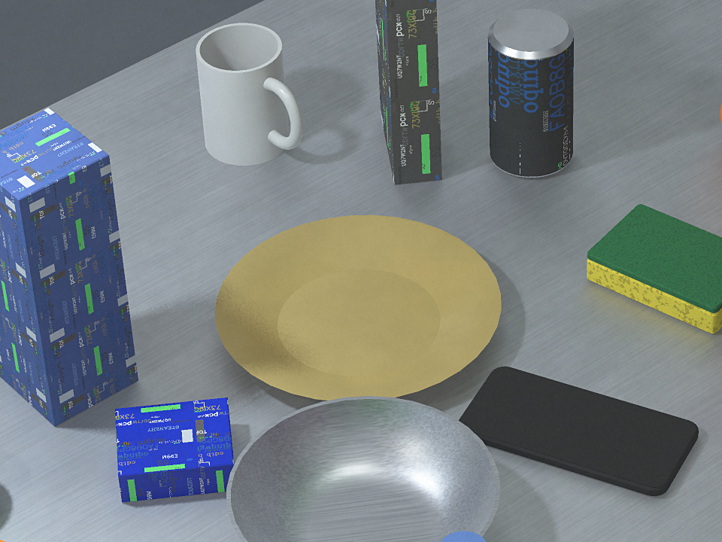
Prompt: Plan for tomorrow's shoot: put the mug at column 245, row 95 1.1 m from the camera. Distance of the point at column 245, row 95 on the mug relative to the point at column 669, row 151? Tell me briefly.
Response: Looks like 0.34 m.

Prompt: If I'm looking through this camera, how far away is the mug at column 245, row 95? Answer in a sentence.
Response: I'd estimate 2.12 m.

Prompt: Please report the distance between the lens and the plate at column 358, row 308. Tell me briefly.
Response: Close to 2.02 m.

